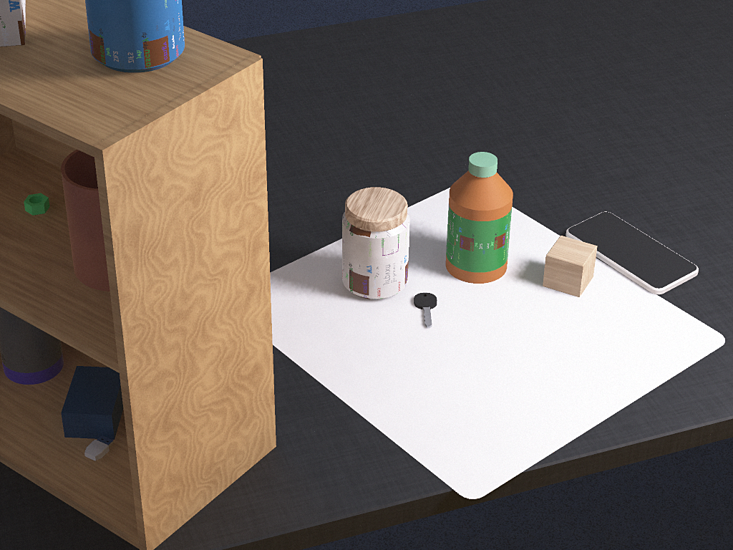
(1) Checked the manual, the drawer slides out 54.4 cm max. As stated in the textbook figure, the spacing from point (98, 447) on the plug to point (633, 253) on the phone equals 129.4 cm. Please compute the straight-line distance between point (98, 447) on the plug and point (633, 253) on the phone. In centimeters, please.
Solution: I get 129.4 cm.
